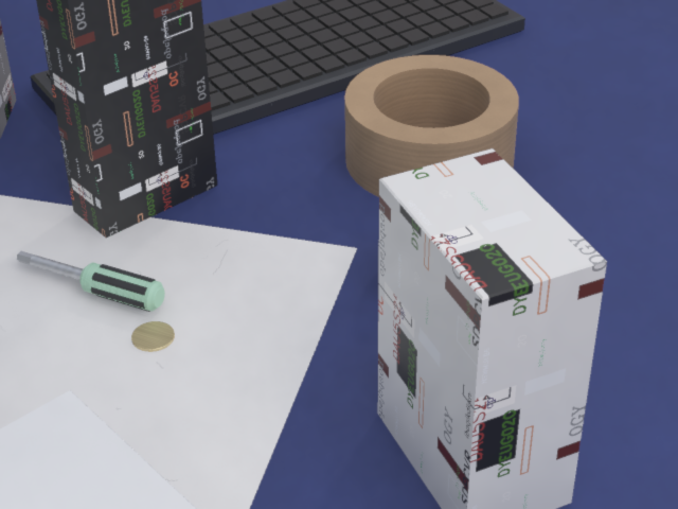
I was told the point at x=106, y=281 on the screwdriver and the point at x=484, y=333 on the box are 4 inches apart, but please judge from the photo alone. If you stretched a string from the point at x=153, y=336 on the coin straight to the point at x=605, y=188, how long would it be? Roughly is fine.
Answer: Roughly 12 inches.
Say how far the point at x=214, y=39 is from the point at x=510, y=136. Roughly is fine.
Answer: Around 10 inches.
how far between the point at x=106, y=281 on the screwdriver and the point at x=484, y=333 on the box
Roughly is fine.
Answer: My estimate is 11 inches.
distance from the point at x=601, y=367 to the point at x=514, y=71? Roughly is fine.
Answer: Roughly 13 inches.
